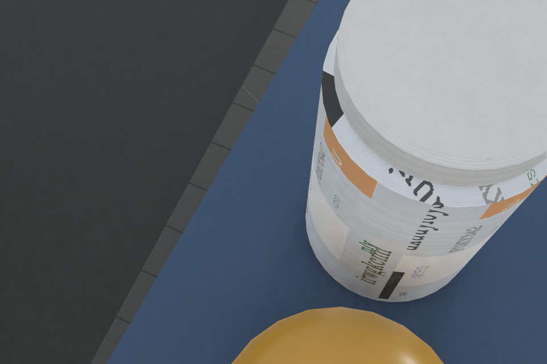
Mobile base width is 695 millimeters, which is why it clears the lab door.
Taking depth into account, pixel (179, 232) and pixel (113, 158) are 734 millimeters apart.
